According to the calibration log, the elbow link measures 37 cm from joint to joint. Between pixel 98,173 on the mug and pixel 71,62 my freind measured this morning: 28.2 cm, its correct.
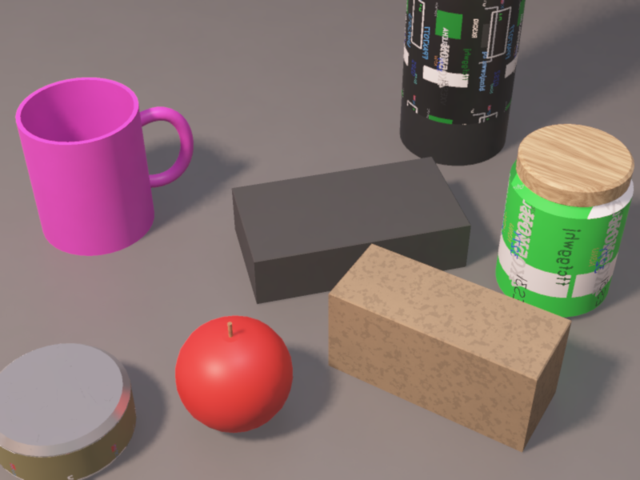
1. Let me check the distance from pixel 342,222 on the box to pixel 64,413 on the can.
22.4 cm
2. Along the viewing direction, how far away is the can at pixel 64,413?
56 cm
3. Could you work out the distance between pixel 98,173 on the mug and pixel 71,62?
28.2 cm
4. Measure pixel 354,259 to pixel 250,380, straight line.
14.5 cm
